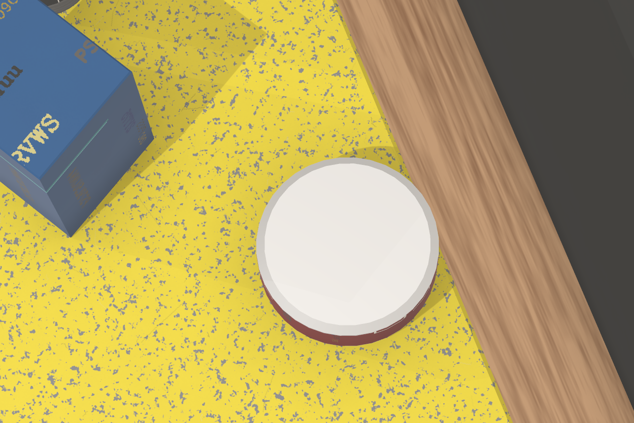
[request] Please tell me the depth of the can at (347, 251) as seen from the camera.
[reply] Looks like 112.1 centimeters.
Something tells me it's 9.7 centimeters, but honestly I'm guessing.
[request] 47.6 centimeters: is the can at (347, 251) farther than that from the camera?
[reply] Yep
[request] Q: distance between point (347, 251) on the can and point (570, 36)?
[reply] Roughly 56.3 centimeters.
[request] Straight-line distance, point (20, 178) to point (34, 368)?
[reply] Somewhere around 10.2 centimeters.
